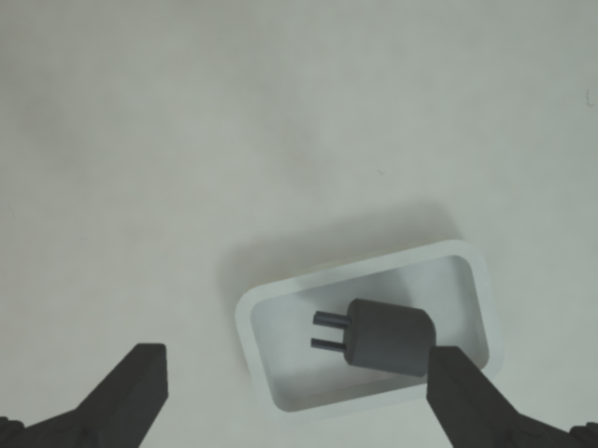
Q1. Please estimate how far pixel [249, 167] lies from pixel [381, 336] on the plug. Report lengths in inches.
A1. 3.8 inches

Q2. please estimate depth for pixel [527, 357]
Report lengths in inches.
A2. 7 inches

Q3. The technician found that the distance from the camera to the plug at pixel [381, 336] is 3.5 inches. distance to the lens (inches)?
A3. 3.5 inches

